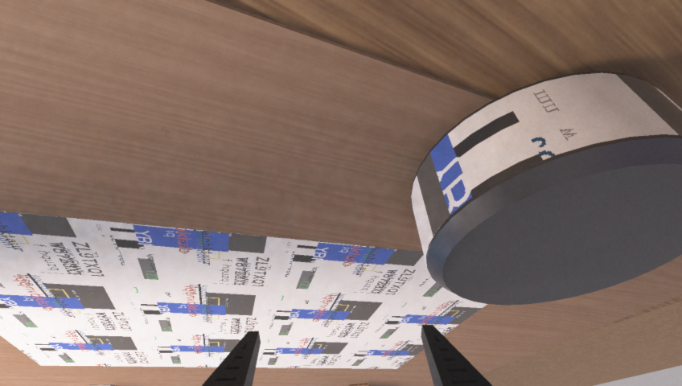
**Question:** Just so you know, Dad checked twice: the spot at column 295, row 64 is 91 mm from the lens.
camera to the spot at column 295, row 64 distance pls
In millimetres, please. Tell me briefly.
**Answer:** It's 91 mm.

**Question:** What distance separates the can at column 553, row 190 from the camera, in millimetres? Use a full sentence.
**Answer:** The camera is 81 mm from the can at column 553, row 190.

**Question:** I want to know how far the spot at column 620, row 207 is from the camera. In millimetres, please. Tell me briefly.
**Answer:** 88 mm.

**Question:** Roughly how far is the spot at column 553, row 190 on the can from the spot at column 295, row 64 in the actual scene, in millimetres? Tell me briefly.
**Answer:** It comes to 71 mm.

